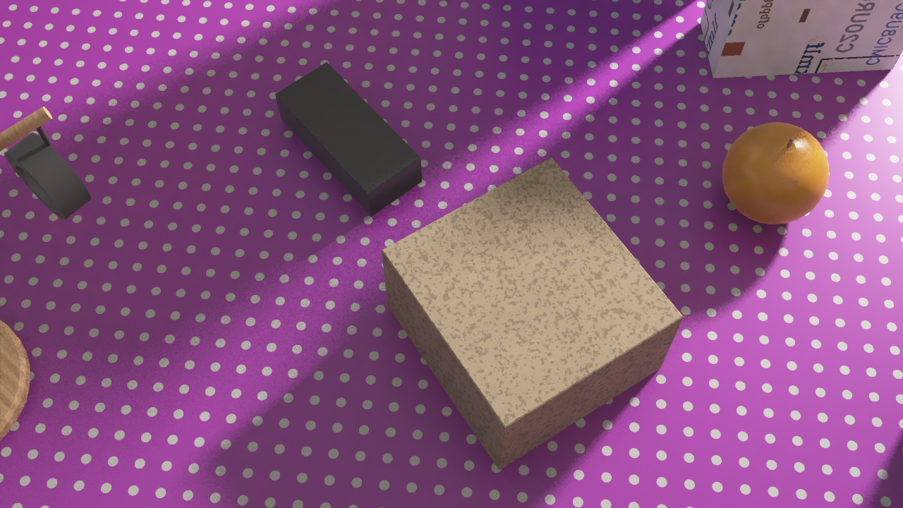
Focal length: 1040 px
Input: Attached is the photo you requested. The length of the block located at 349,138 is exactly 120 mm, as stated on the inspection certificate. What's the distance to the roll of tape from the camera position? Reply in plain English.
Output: 569 mm from the camera.
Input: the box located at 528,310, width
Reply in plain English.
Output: 150 mm wide.
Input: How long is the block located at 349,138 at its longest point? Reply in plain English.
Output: 120 mm.
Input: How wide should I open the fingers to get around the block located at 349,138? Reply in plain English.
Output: 54 mm wide.
